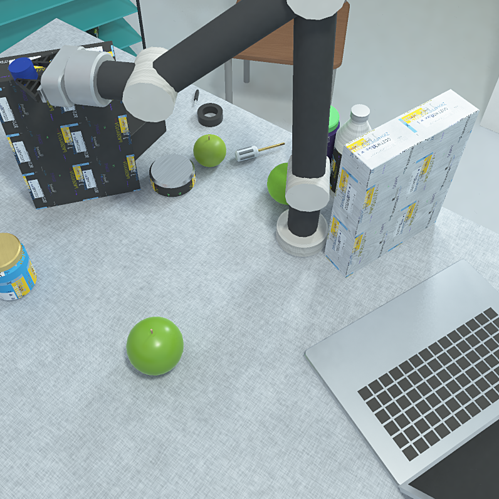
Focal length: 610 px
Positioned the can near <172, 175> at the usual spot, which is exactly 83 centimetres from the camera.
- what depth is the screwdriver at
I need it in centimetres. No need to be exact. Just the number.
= 87
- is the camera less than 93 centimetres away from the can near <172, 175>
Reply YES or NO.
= YES.
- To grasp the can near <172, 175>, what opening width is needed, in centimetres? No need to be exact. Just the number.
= 6
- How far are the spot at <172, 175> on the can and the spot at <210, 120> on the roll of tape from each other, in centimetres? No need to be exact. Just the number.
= 13
